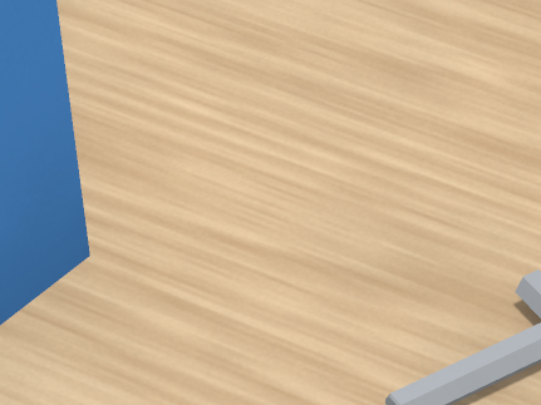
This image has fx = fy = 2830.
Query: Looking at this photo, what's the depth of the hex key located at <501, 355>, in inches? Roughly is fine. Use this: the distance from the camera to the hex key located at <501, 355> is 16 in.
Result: 16
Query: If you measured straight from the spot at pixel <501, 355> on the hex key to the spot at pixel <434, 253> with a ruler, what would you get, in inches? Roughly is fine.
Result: 1
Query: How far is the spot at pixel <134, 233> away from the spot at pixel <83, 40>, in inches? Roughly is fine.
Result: 2
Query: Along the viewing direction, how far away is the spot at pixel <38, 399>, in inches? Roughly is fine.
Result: 16
